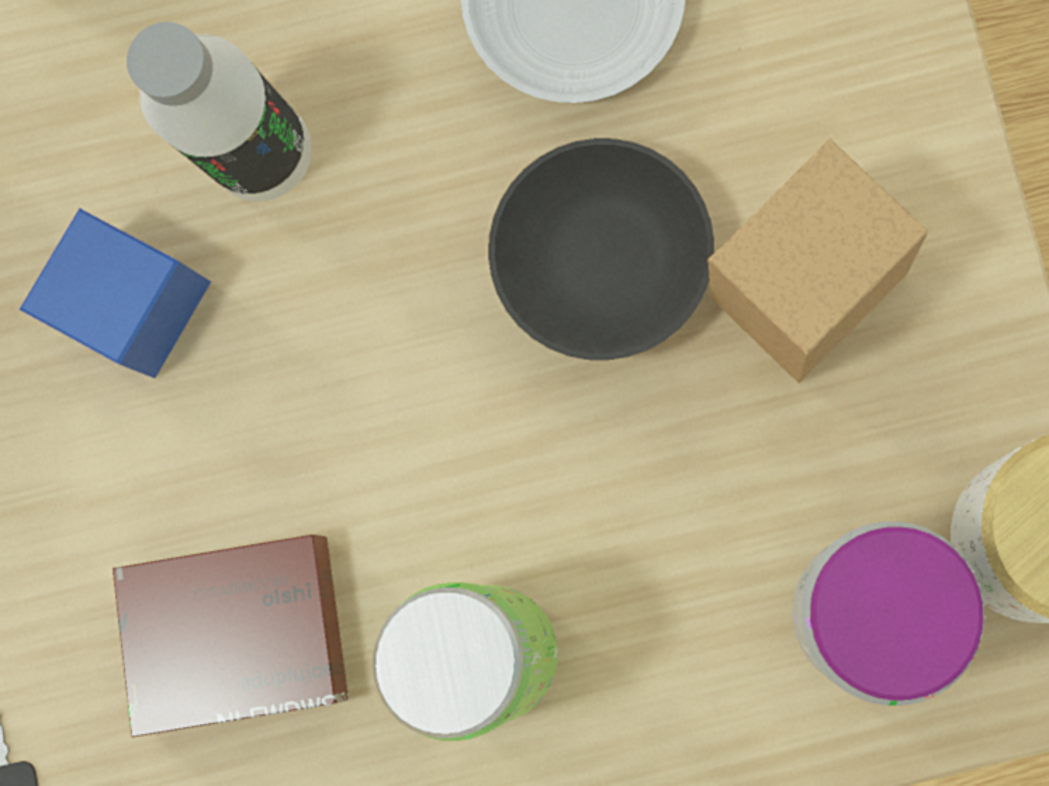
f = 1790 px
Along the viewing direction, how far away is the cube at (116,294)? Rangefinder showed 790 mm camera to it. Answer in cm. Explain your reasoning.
Depth ~ 79.0 cm (from the question)
There's nothing to calculate: the depth is 79.0 cm.
